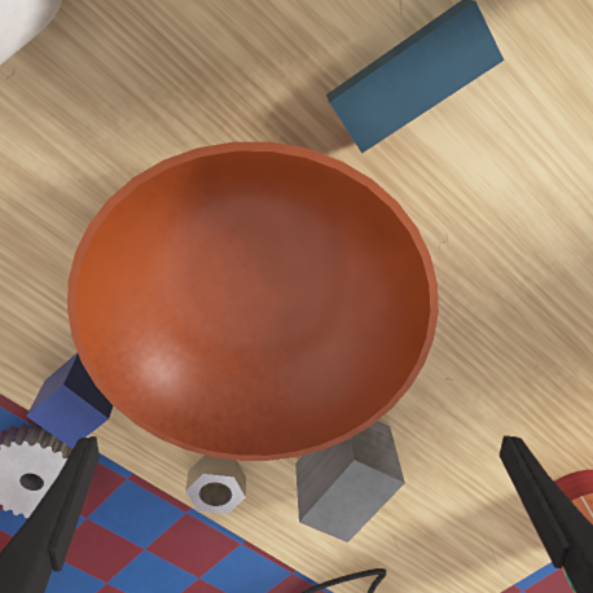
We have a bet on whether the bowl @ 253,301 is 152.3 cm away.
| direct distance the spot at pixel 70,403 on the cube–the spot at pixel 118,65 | 13.7 cm. |
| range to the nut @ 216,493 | 31.1 cm. |
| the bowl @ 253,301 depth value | 25.9 cm. |
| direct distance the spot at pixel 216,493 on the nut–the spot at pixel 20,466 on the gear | 9.6 cm. |
